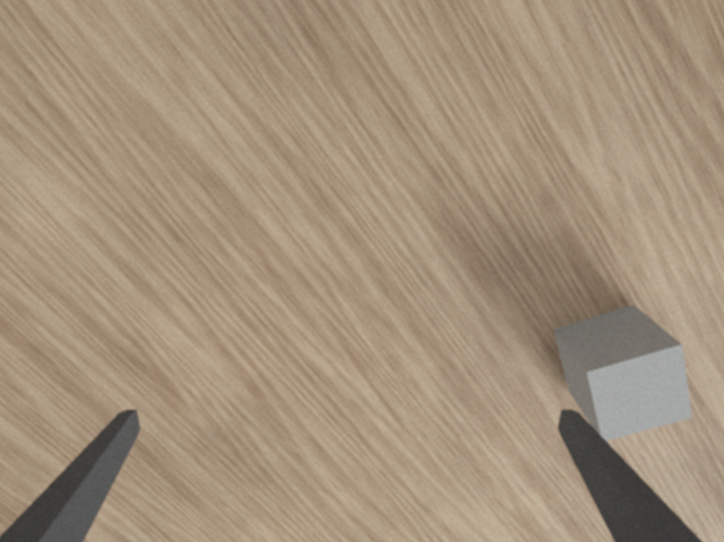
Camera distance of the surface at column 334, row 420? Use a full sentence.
Relative to the camera, the surface at column 334, row 420 sits at a depth of 0.166 m.

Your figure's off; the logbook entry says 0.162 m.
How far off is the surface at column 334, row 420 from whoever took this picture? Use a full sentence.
The z-distance from the camera to the surface at column 334, row 420 is 0.162 m.

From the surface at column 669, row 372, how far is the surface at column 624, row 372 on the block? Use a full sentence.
The 3D distance between the surface at column 624, row 372 on the block and the surface at column 669, row 372 comes to 0.011 m.

